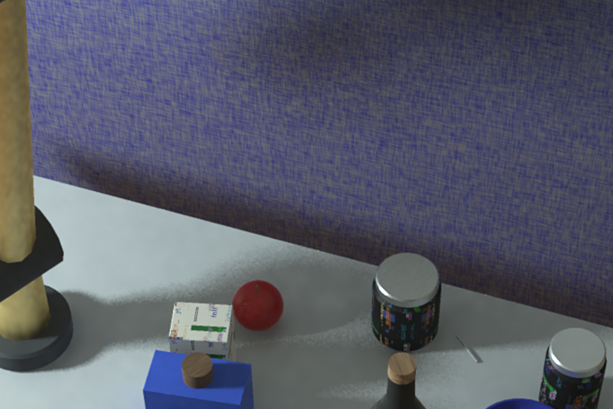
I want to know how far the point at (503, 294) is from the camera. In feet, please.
8.4 feet

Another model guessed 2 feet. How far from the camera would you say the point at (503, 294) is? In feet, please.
8.4 feet

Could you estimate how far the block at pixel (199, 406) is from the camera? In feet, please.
6.4 feet

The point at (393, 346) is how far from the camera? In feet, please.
6.8 feet

